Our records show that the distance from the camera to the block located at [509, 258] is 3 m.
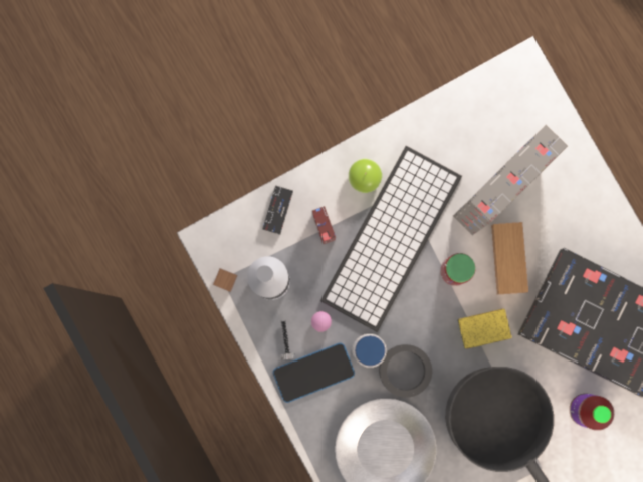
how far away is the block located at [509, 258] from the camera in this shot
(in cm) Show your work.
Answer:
Depth ≈ 300.0 cm (your figure)
Answer: 300.0 cm
